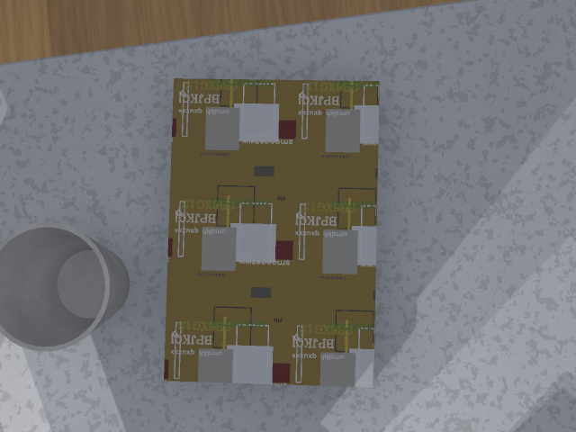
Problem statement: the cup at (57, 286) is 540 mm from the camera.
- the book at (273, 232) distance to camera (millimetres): 517
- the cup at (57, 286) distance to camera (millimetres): 540
